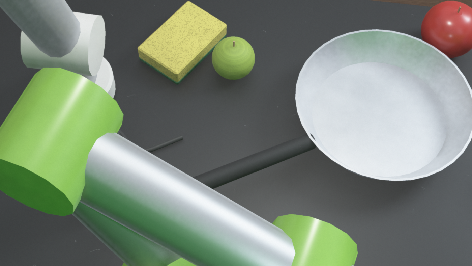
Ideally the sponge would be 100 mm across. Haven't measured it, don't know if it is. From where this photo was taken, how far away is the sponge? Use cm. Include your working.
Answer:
Actual size: about 7.9 cm
Edges: (163, 23), (201, 61)
Size in pixels = sqrt((201 - 163)^2 + (61 - 23)^2) = 54 px
Focal length: about 700 px
Distance = focal length * actual size / size in pixels = 700 * 7.9 / 54 = 102.4 cm
